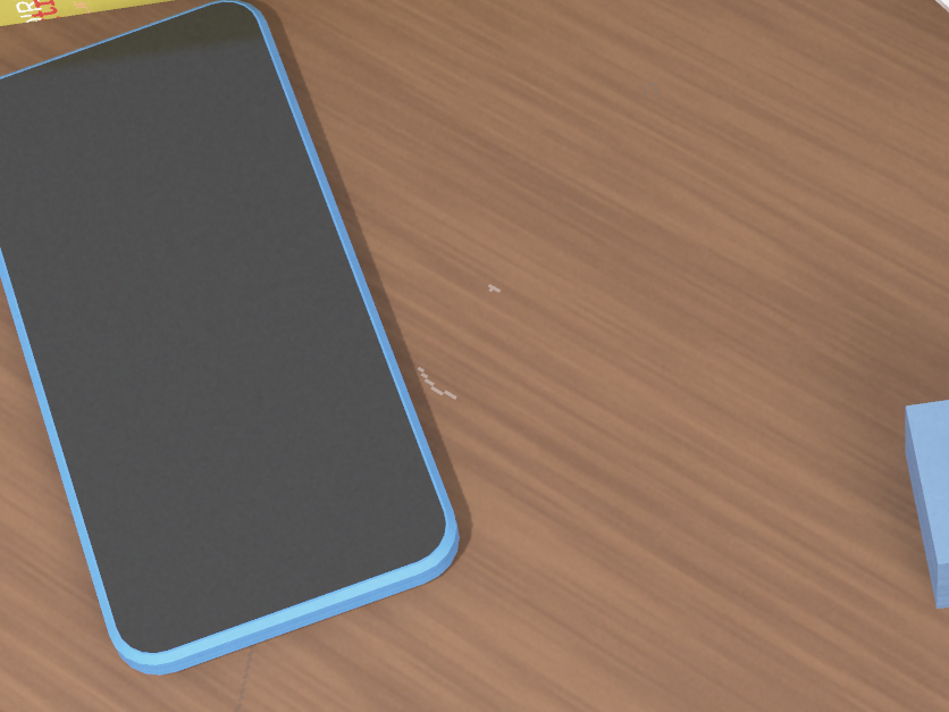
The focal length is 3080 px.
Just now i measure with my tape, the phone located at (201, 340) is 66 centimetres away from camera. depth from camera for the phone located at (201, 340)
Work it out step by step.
Distance = 66.0 cm (as stated)
There's nothing to calculate: the depth is 66.0 cm.
